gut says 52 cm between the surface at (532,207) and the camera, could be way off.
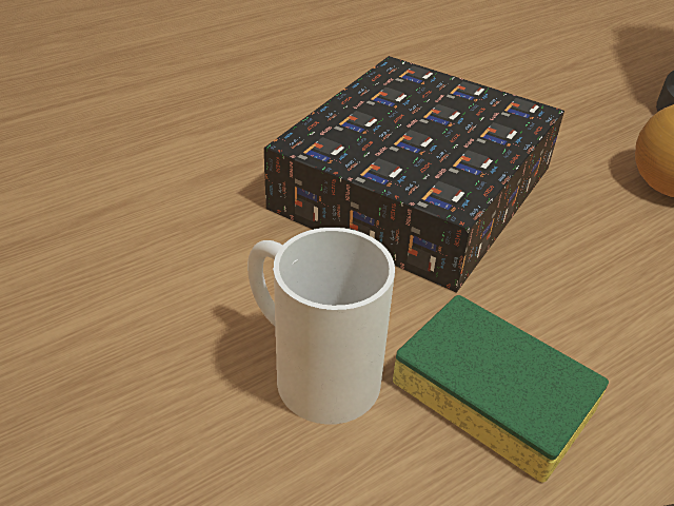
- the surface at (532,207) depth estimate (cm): 59
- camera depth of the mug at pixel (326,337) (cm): 37
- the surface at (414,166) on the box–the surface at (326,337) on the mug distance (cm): 20
